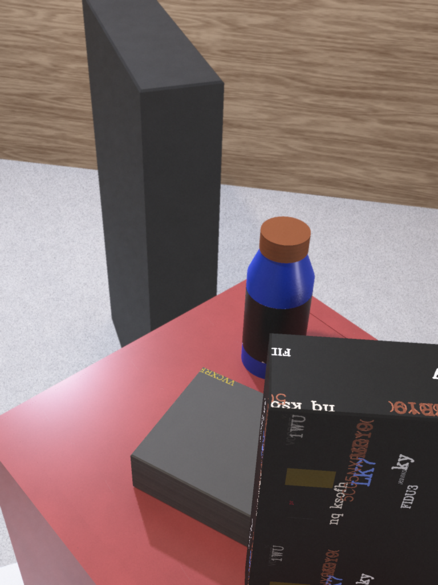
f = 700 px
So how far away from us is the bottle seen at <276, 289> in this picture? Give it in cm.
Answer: Approximately 42 cm.
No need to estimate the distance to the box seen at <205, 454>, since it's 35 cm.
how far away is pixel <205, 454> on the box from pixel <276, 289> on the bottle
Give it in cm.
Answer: Approximately 9.7 cm.
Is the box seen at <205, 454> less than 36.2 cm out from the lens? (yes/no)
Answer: Yes.
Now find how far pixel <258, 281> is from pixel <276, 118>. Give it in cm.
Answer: Approximately 222.8 cm.
